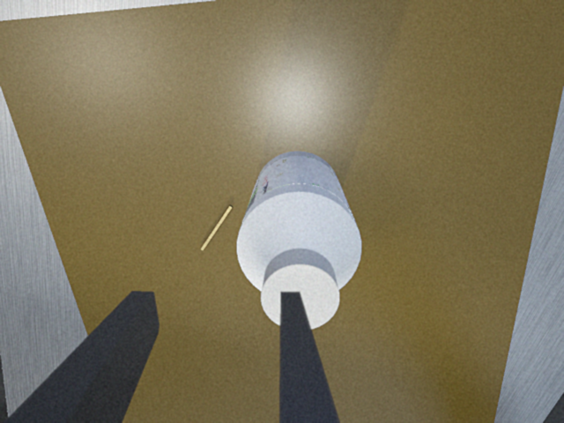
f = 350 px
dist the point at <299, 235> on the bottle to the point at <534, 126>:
191 mm
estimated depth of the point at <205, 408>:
336 mm
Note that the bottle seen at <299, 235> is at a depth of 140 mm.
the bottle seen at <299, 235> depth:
140 mm
